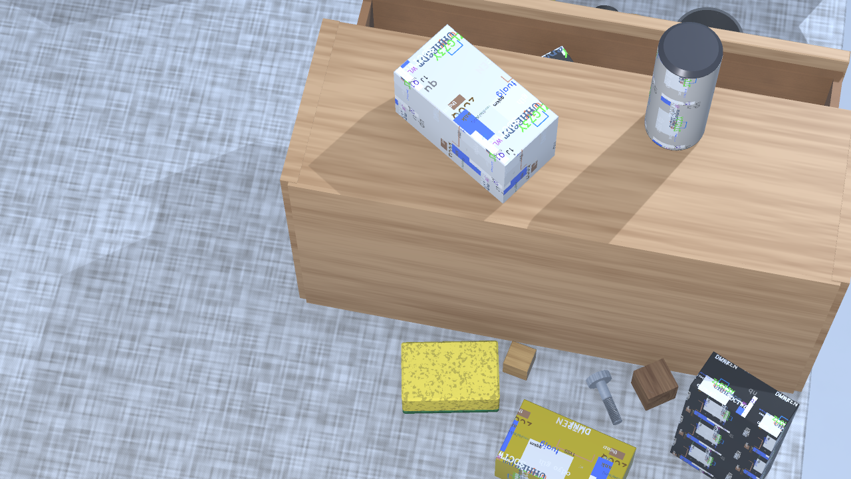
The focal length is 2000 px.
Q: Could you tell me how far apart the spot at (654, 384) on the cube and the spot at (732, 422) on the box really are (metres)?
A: 0.16 m
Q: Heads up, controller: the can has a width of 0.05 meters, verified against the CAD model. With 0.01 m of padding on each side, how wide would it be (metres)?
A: 0.07 m
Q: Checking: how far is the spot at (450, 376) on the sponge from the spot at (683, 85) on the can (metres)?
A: 0.39 m
